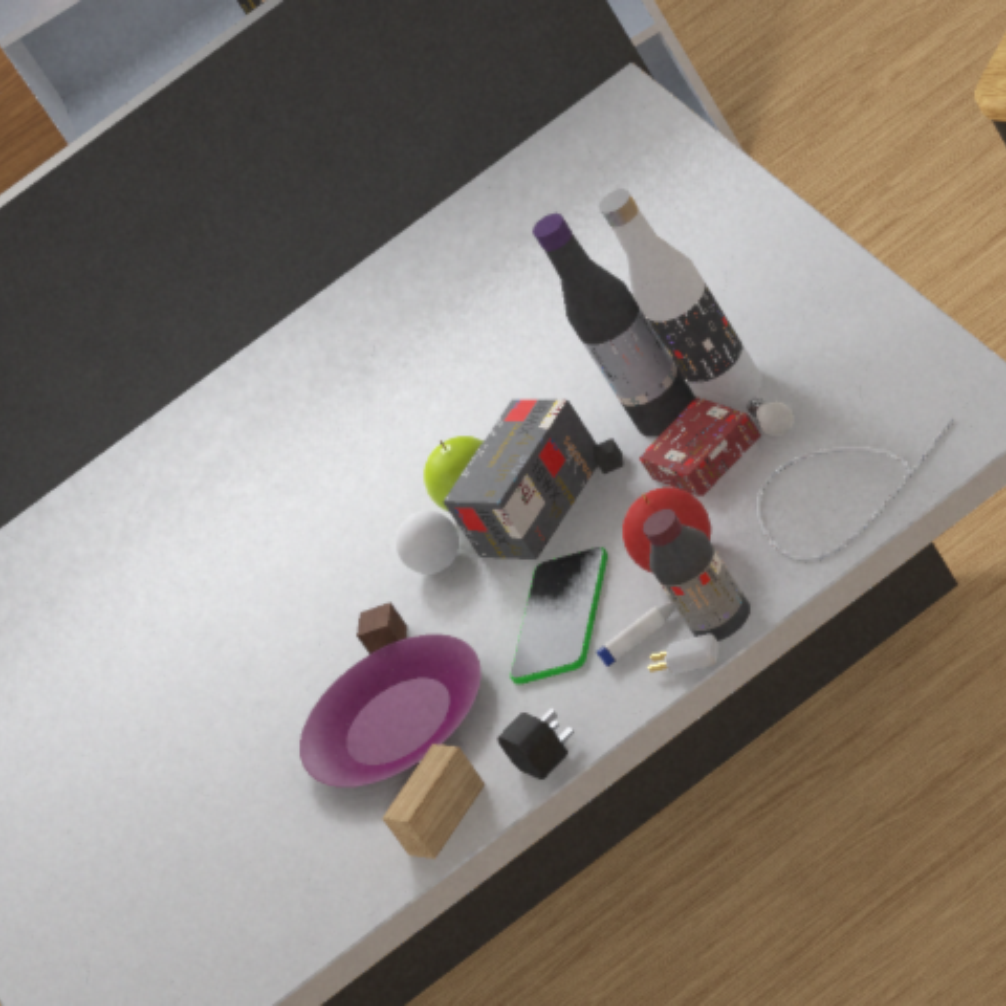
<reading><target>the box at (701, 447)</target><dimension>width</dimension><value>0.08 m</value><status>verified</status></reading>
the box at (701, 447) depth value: 3.8 m
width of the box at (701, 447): 0.08 m
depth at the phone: 3.75 m
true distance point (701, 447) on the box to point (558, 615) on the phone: 0.17 m
